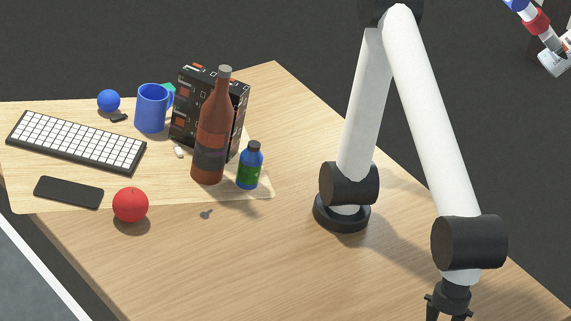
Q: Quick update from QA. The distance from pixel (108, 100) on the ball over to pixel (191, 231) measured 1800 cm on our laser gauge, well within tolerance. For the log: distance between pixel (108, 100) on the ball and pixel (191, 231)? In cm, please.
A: Roughly 45 cm. The 1800 cm figure must have the wrong number or unit.
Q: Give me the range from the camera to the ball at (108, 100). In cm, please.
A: 312 cm
